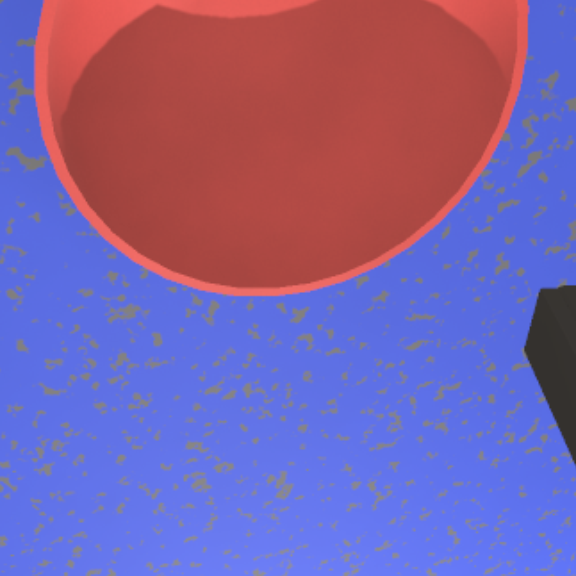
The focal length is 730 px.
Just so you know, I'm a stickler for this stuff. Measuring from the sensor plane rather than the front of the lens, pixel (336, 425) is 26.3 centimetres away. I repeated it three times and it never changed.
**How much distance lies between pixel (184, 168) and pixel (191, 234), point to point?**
Straight line: 1.7 centimetres.

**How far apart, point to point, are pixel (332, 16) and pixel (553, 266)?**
It comes to 11.9 centimetres.

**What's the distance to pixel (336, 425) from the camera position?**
The depth is 26.3 centimetres.

